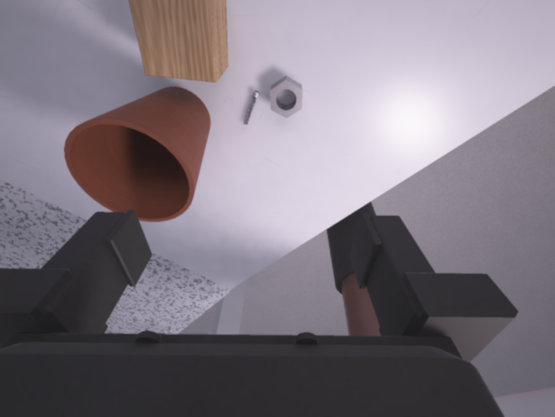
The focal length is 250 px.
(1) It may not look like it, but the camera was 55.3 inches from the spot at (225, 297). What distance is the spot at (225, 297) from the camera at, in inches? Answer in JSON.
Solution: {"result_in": 55.3}
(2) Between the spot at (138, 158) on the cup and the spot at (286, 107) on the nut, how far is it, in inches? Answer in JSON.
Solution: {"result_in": 5}
